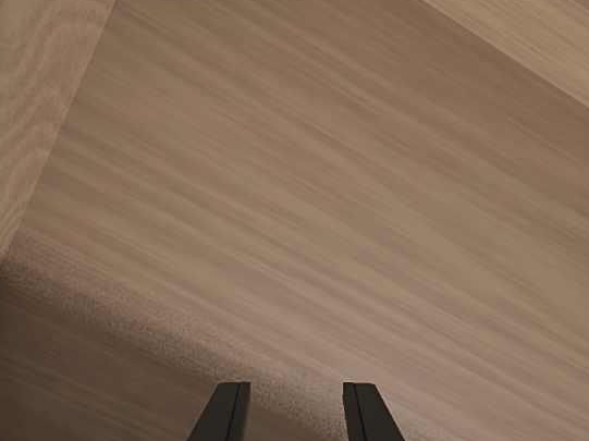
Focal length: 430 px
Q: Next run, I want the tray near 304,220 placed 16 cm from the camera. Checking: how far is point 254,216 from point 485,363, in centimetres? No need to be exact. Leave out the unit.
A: 8
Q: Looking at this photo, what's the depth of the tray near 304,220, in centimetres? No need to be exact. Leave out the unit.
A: 12
